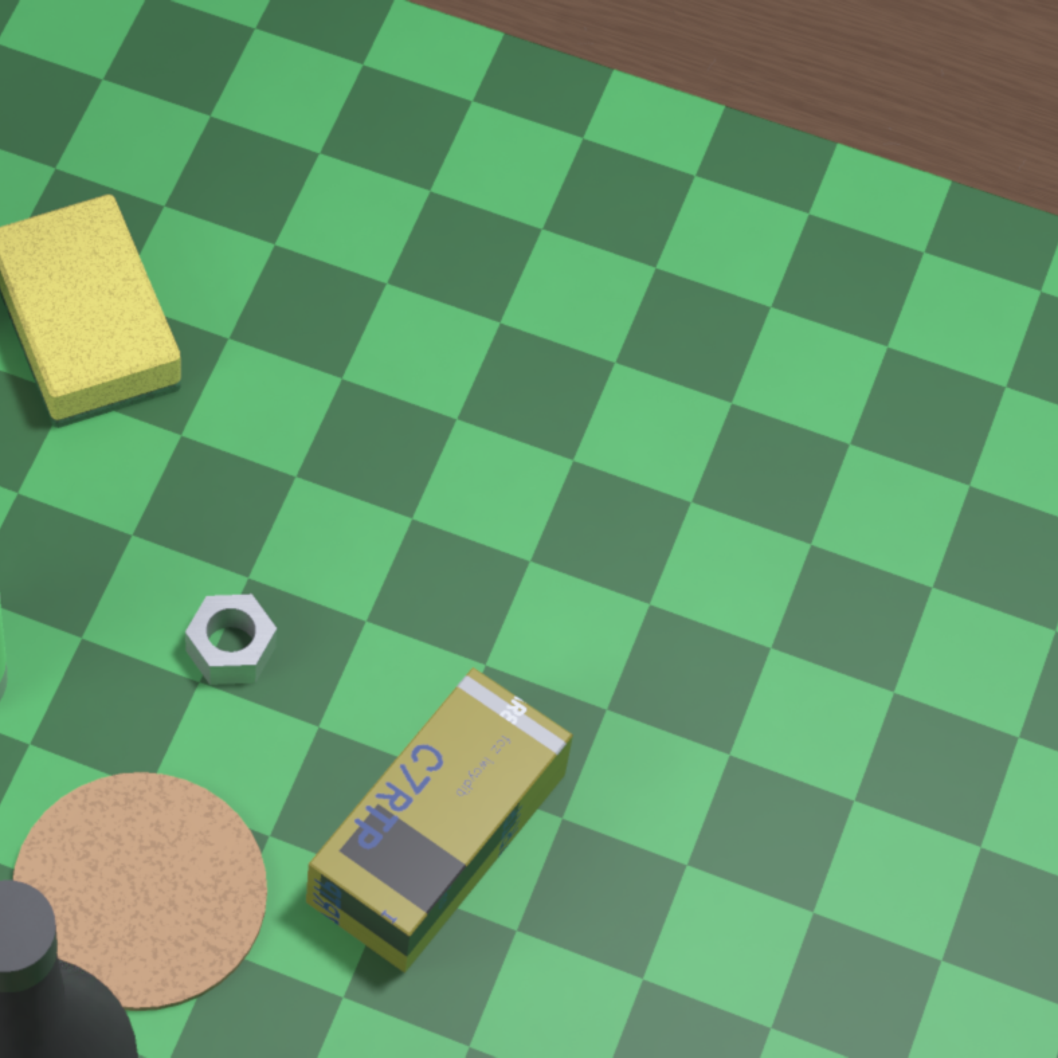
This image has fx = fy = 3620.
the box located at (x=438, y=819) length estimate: 0.11 m
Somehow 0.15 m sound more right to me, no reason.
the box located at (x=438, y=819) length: 0.11 m
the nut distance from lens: 1.48 m
